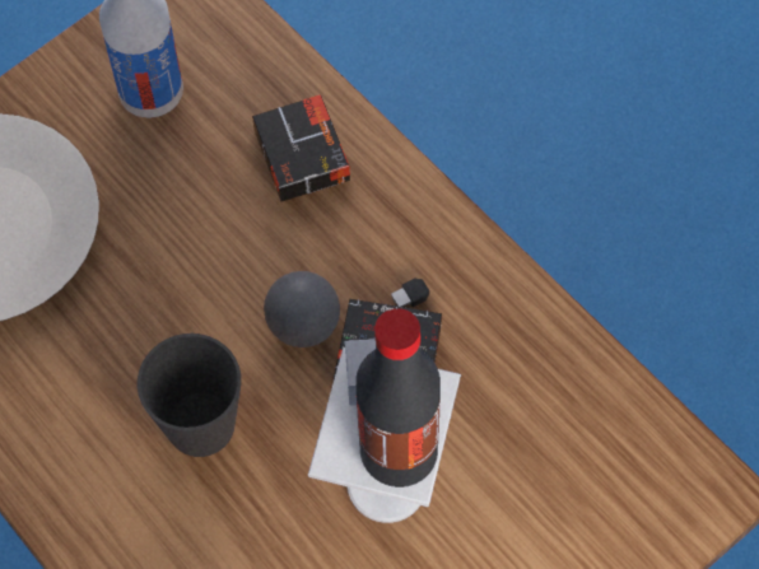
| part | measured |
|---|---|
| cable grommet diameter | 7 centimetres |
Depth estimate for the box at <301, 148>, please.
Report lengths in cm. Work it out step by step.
Real size: about 7.1 cm
Endpoints: (265, 161), (337, 134)
Apparent size = sqrt((337 - 265)^2 + (161 - 134)^2) = 77 px
Focal length: about 1860 px
Distance from the camera = focal length * real size / apparent size = 1860 * 7.1 / 77 = 171.5 cm
